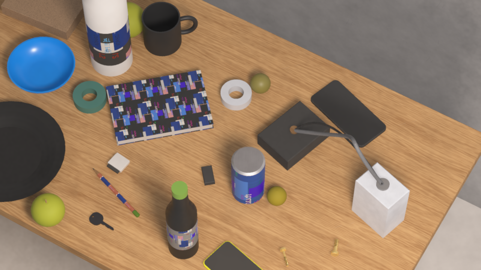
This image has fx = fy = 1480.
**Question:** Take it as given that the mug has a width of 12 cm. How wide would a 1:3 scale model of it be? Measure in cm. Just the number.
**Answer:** 4

